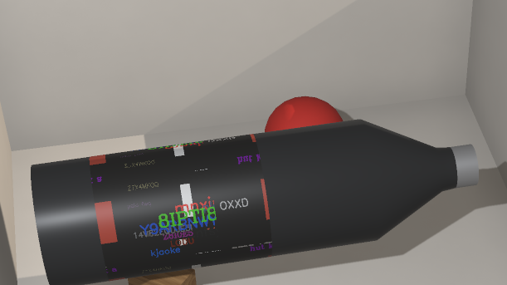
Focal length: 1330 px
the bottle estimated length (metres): 0.312
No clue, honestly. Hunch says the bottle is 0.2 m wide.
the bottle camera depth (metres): 0.905
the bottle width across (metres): 0.086
